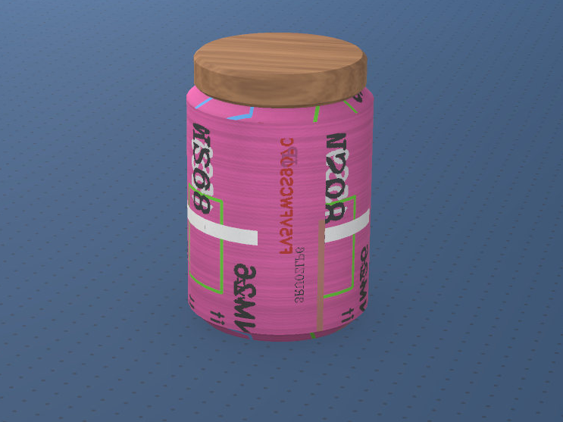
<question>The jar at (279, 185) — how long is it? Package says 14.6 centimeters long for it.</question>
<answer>14.6 centimeters</answer>
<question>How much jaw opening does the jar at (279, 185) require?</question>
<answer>About 8.4 centimeters</answer>
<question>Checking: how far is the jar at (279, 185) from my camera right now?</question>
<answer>About 78.7 centimeters</answer>
